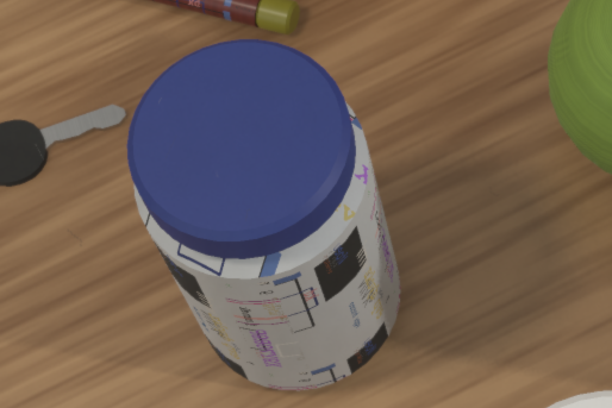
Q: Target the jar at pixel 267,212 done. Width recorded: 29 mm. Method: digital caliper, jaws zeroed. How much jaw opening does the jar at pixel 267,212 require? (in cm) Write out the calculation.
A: Real size ≈ 2.9 cm, as given
Answer: 2.9 cm
